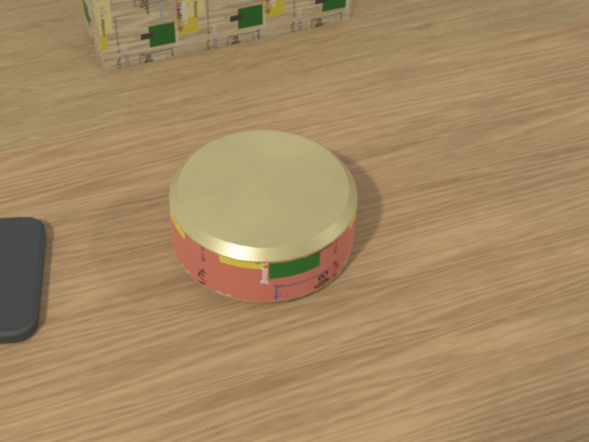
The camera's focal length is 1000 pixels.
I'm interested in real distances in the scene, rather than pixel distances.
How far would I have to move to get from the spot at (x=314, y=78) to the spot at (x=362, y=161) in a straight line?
122.4 cm

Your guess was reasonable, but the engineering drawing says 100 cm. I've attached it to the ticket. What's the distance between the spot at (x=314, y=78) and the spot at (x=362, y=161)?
100 cm

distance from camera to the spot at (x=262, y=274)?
34.9 cm

